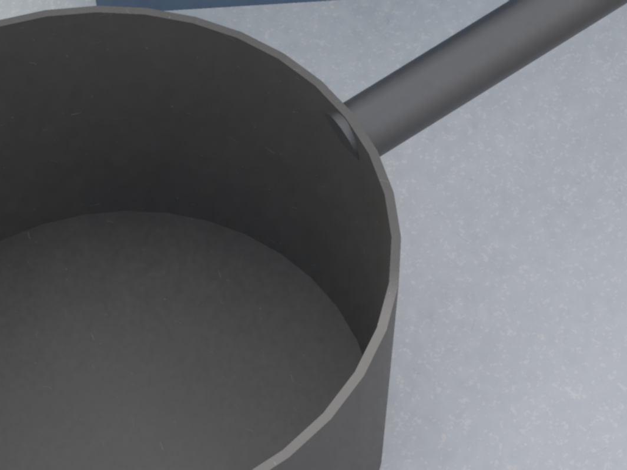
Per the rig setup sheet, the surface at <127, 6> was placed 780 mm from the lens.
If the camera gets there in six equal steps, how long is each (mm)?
130 mm
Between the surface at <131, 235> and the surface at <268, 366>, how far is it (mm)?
Approx. 81 mm
